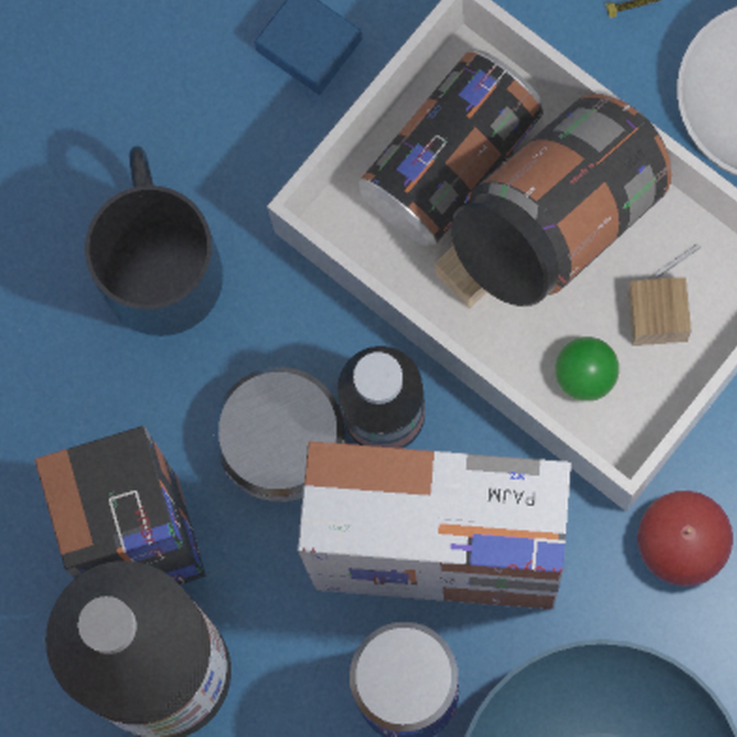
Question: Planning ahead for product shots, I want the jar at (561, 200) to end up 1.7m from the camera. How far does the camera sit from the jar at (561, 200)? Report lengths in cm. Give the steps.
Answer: True size ≈ 15.2 cm
Opposite edges: (474, 278), (648, 120)
Size in the image = sqrt((648 - 474)^2 + (278 - 120)^2) = 235 px
Focal length ≈ 2980 px
Depth = focal length * true size / size in the image = 2980 * 15.2 / 235 = 192.7 cm
